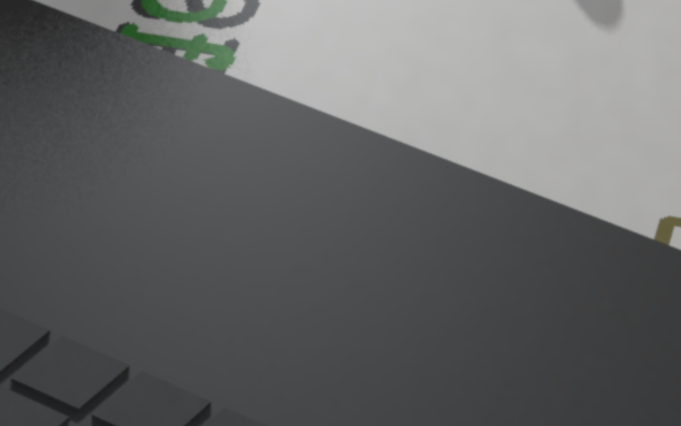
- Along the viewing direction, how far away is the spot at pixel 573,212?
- Somewhere near 68.8 cm.
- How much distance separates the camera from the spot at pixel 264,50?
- It's roughly 75.7 cm from the lens.
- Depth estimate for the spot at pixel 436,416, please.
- Its depth is about 63.4 cm.
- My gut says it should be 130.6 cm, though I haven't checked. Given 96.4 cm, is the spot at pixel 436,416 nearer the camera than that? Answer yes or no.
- Yes
